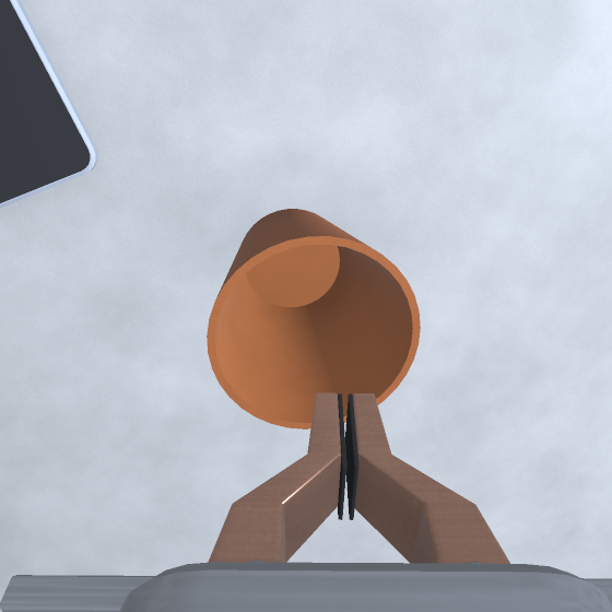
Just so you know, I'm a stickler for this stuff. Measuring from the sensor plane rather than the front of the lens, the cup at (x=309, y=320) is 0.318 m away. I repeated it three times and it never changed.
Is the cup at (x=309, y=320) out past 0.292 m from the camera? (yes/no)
yes
